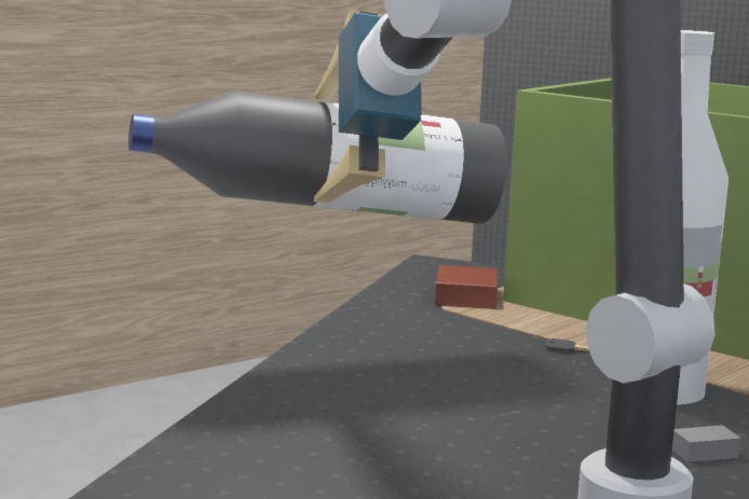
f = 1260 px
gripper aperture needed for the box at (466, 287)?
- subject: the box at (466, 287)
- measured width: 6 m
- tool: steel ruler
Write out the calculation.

6 m can't be right, so I'll go by the picture.
Distance ≈ 127.7 cm
Endpoints: (436, 285), (496, 288)
Size in the image = √((496 - 436)² + (288 - 285)²) = 60 px
True size = distance · size in the image / focal length = 127.7 · 60 / 1260 = 6.1 cm
